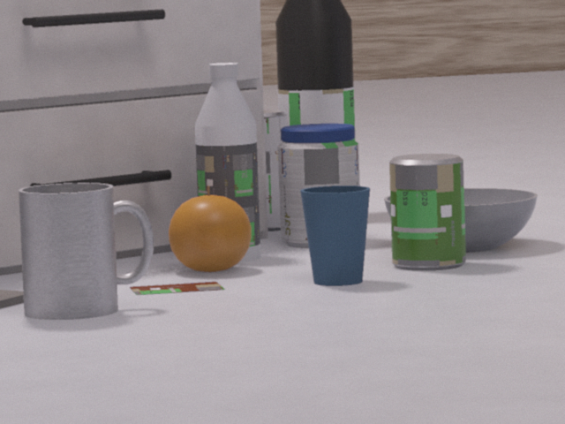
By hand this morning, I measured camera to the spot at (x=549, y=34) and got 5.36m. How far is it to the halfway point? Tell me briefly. It works out to 2.68m.
